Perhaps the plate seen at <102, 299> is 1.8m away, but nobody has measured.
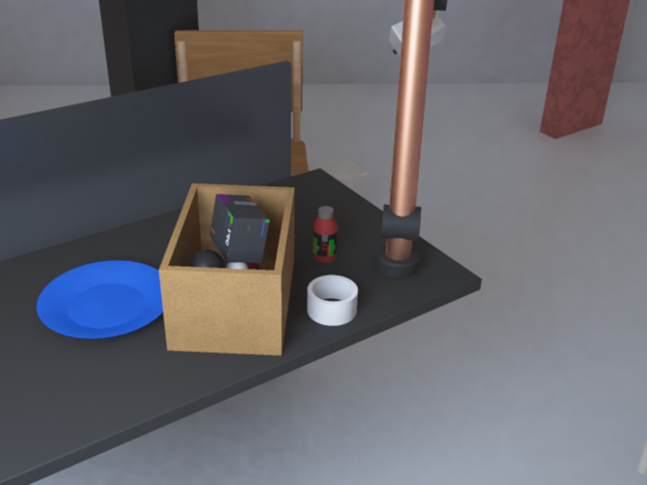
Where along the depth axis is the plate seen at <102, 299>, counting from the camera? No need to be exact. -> Approximately 1.5m.
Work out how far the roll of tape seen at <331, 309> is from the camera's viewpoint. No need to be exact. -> 1.4m or so.
